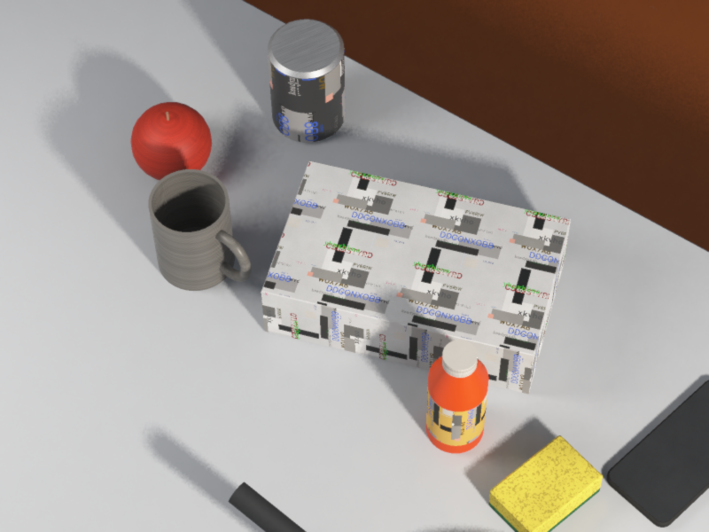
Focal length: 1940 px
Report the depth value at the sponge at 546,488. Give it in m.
The sponge at 546,488 sits about 1.69 meters away.
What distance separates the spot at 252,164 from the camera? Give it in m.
1.92 meters.
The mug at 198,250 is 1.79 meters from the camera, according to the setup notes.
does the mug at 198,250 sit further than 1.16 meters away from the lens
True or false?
True
